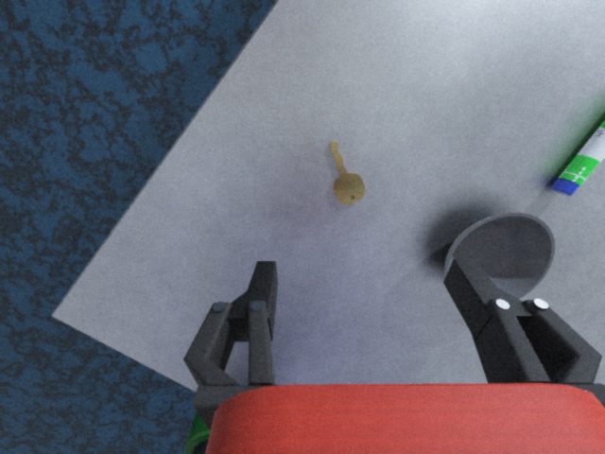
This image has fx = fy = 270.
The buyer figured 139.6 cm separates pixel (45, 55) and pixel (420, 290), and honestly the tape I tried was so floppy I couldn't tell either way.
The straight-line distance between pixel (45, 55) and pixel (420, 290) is 104.1 cm.
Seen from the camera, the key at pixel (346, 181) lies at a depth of 23.1 cm.
